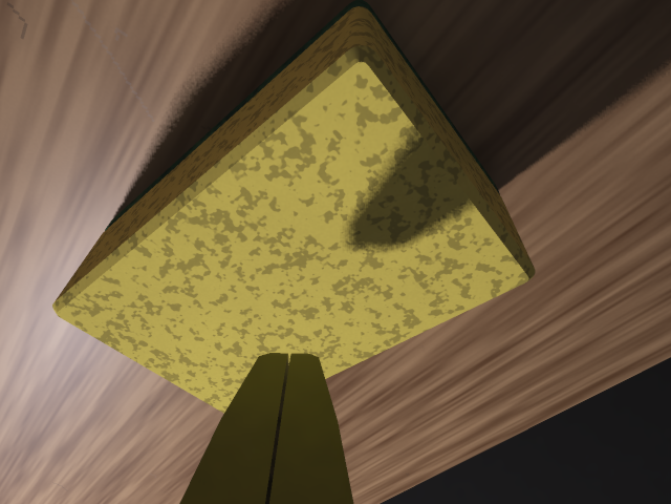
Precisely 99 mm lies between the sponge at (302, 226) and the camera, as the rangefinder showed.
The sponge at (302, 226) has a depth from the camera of 99 mm.
